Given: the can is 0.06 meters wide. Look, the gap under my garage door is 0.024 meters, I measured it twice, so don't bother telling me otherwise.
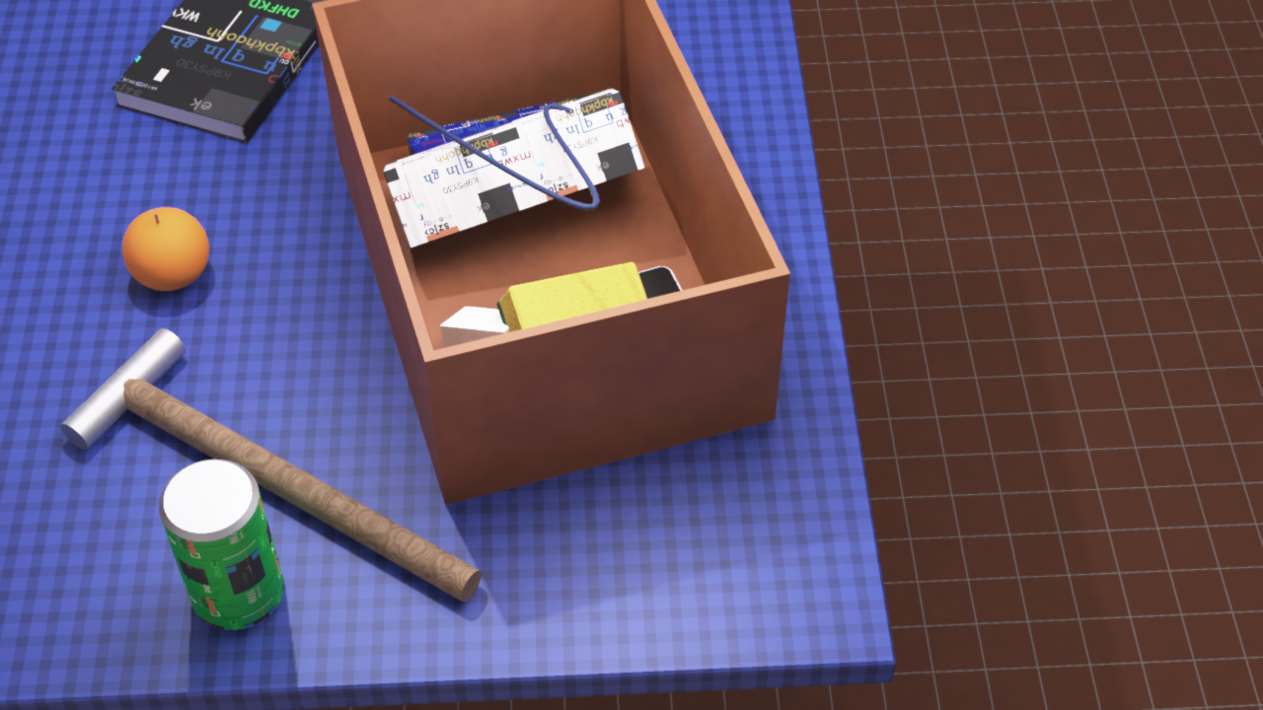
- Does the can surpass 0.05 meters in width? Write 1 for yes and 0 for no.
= 1
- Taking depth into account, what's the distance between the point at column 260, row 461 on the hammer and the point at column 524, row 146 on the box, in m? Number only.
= 0.3
